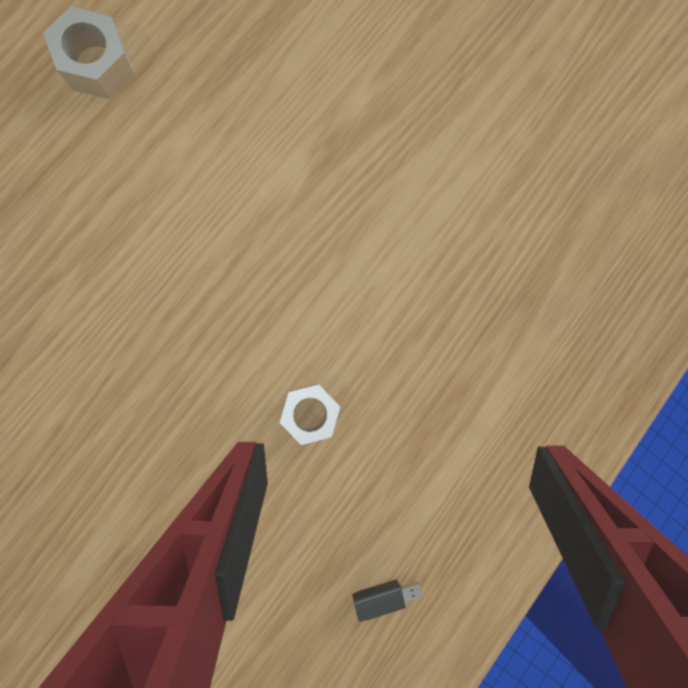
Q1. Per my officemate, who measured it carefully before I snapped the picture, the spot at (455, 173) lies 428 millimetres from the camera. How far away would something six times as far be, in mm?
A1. It works out to 2568 millimetres.

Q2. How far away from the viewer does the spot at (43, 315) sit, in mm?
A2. It's 376 millimetres away.

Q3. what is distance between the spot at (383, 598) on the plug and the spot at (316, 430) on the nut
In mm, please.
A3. I get 155 millimetres.

